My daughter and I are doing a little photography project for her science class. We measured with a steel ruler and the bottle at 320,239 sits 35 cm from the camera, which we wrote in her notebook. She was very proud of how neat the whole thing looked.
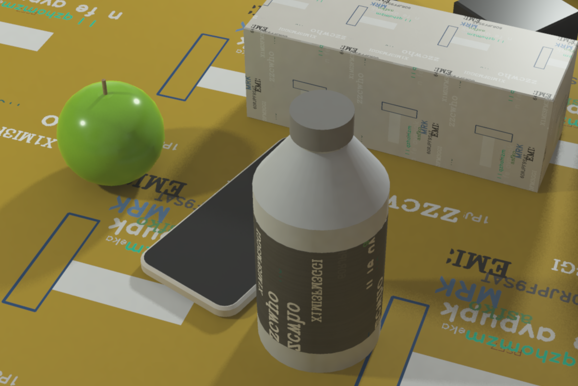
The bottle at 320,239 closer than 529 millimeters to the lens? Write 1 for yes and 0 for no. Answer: 1
